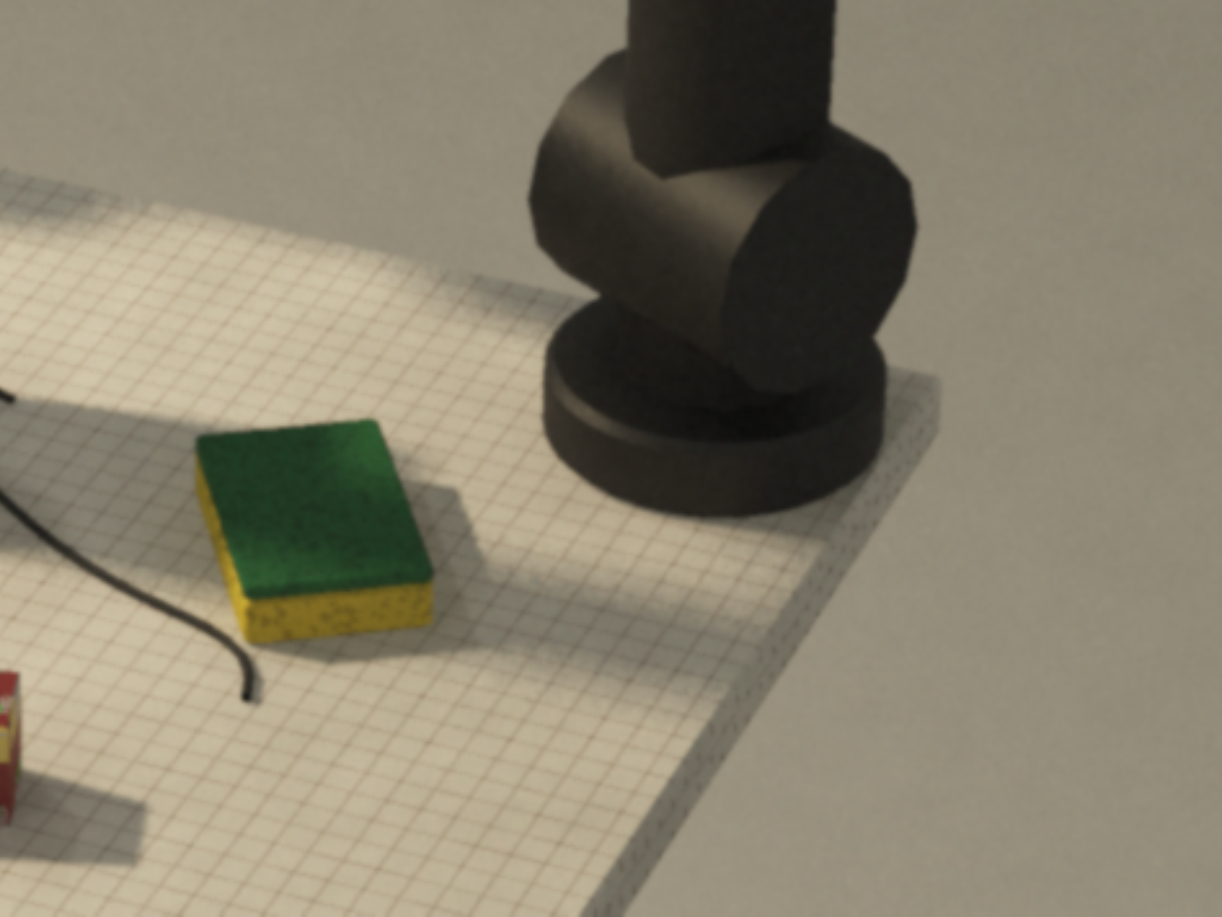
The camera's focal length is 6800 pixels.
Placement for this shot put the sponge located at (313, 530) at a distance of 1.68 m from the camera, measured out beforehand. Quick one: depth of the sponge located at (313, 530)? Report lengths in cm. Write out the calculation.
Distance = 168.0 cm, as given
Answer: 168.0 cm
